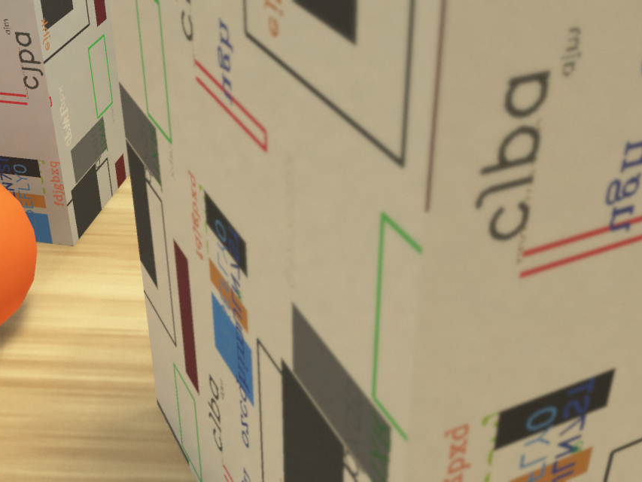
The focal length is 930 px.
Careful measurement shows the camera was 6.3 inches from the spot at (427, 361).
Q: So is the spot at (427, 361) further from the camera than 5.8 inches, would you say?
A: yes
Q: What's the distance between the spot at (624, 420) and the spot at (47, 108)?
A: 12.8 inches
